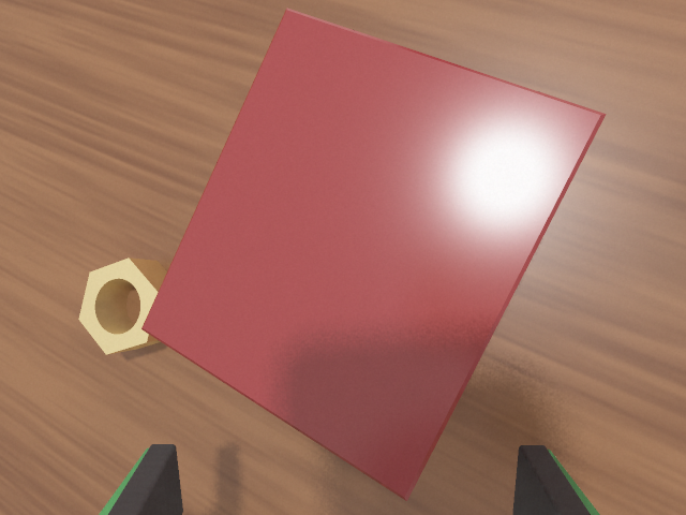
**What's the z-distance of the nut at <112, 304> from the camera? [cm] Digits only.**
18.2

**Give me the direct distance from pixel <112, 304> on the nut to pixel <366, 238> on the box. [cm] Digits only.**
13.1

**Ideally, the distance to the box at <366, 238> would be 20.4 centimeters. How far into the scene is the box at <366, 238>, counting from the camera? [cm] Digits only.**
9.6

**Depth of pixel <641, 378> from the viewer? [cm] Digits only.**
14.2

